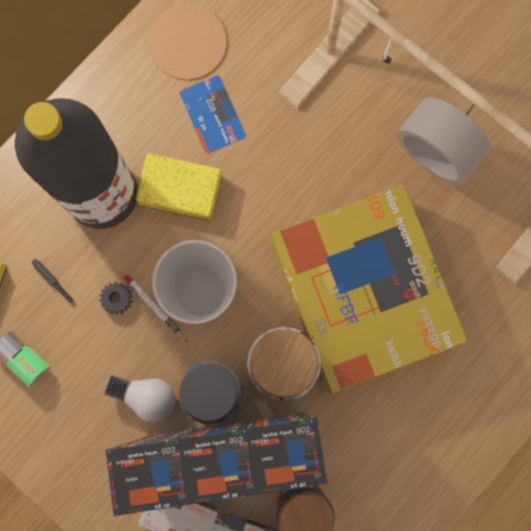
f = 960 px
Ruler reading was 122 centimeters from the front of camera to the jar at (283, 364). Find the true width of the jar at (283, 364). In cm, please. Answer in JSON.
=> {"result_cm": 9.1}
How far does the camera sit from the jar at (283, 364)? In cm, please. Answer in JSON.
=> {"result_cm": 122}
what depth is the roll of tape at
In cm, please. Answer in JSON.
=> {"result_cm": 125.9}
